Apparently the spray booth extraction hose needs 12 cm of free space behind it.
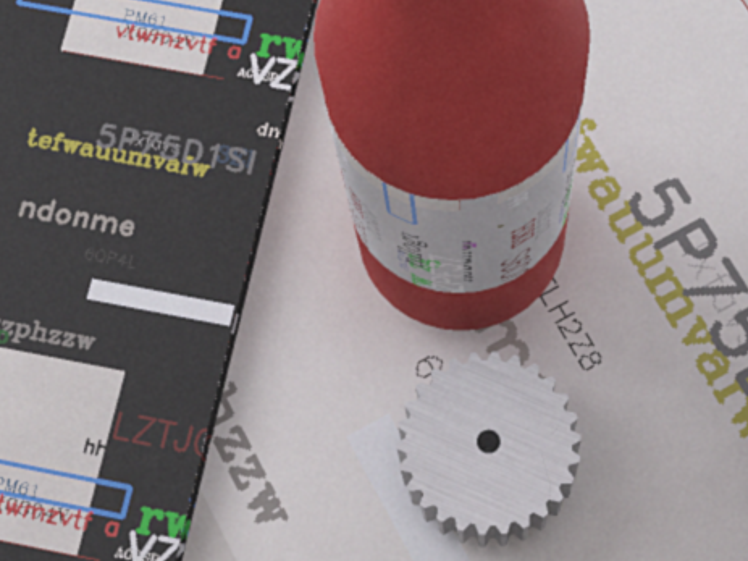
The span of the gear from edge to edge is 4.8 cm.
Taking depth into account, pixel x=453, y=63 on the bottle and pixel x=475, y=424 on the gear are 15 cm apart.
